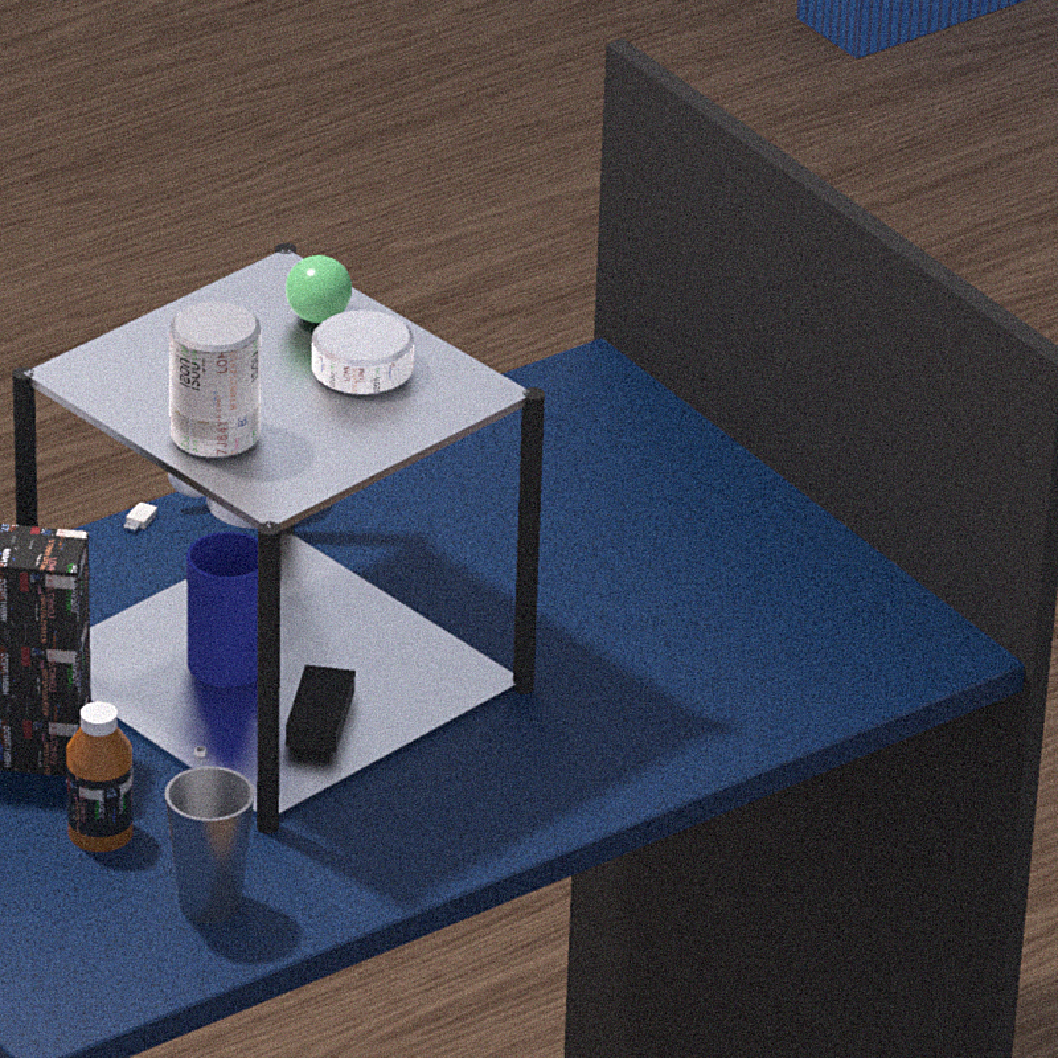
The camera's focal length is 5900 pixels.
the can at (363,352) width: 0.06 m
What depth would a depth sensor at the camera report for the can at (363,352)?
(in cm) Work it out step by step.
Real size = 6.0 cm (from the question)
Opposite edges: (312, 353), (413, 353)
Size in pixels = 413 - 312 = 101 px
Depth = focal length * real size / size in pixels = 5900 * 6.0 / 101 = 350.5 cm
